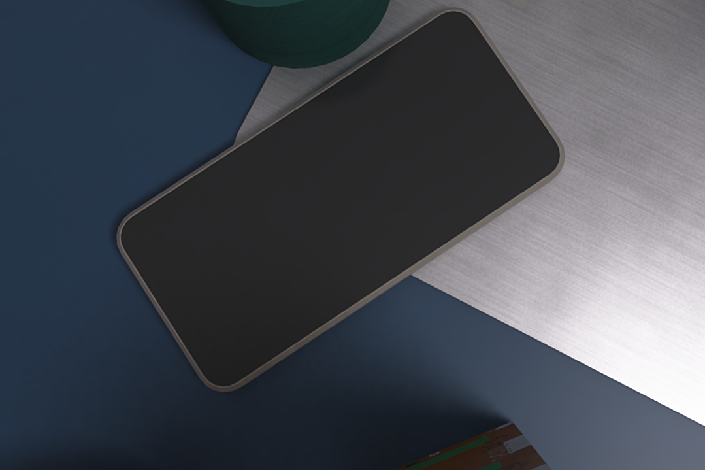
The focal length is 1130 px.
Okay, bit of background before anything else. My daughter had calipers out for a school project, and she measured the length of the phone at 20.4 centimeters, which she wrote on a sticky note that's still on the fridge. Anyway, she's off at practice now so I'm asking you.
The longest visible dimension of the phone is 20.4 centimeters.
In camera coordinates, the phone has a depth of 54 centimeters.
